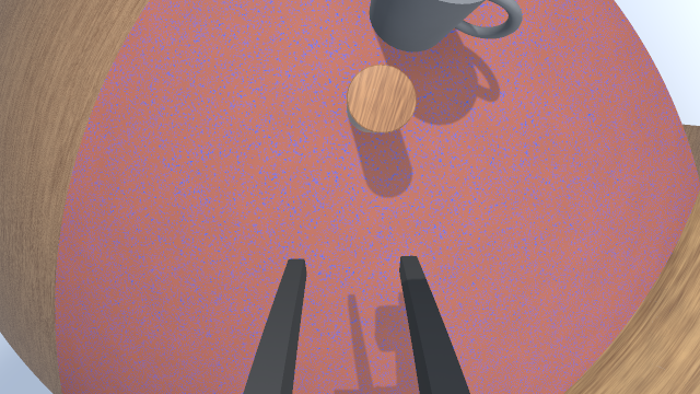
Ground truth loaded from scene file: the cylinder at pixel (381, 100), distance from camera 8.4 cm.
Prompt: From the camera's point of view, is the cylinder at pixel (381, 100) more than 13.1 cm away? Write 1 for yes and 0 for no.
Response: 0

